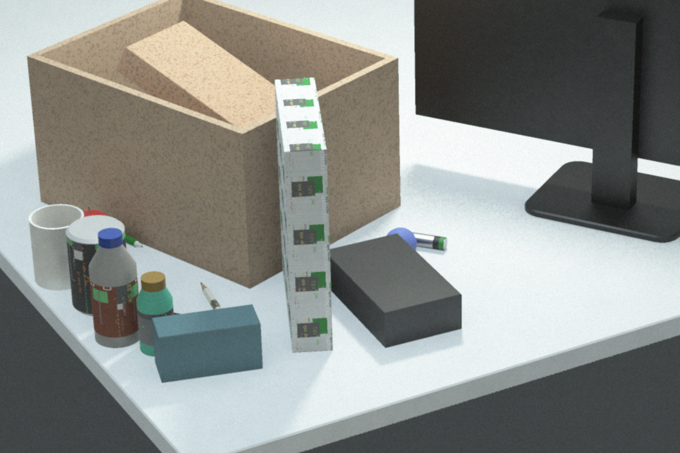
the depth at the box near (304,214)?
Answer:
About 9.1 ft
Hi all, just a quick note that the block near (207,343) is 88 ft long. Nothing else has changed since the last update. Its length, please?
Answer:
It looks closer to 0.4 ft, so I'd double-check that 88 ft.
